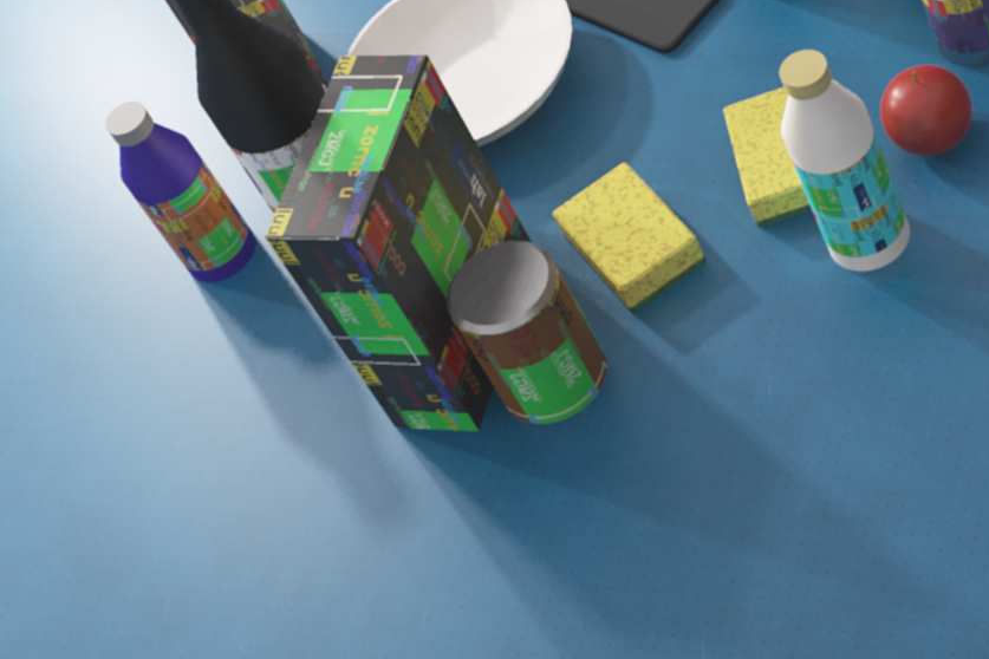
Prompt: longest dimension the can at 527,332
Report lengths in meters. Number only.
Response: 0.12

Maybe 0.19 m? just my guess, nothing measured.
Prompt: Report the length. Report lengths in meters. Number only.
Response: 0.12

